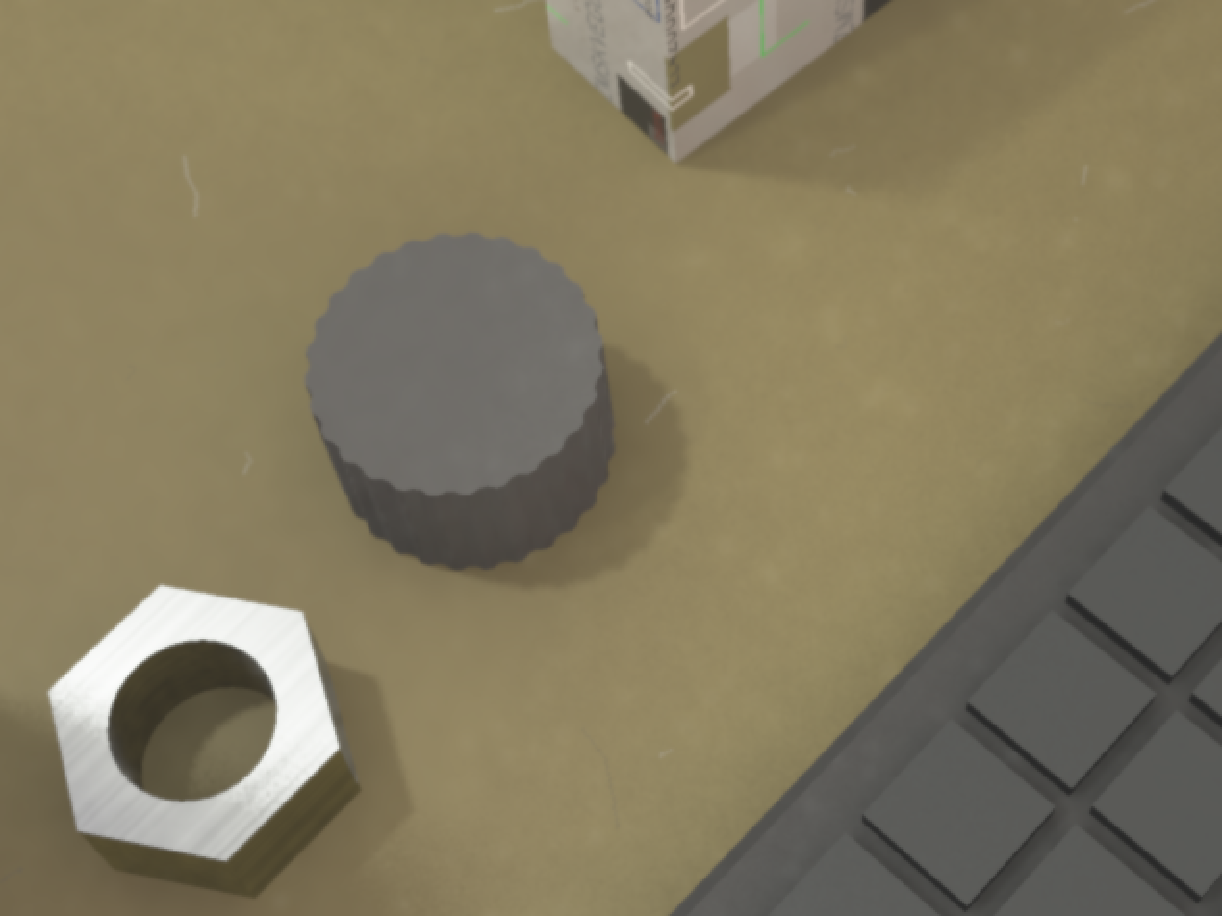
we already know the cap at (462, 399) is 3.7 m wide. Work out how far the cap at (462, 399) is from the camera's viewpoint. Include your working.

3.7 m can't be right, so I'll go by the picture.
True size ~ 3.7 cm
Endpoints: (322, 435), (605, 368)
Size in the image = sqrt((605 - 322)**2 + (435 - 368)**2) = 291 px
Focal length ~ 2280 px
Distance = focal length * true size / size in the image = 2280 * 3.7 / 291 = 29.0 cm
